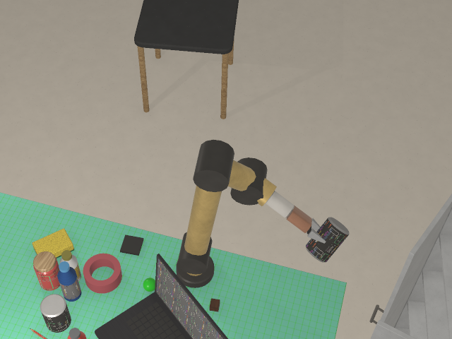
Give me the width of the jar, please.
0.07 metres
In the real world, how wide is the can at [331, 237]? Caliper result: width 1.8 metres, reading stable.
I think there's been a mix-up: it looks like 0.07 metres, not 1.8 metres.
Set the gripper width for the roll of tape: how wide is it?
0.11 metres
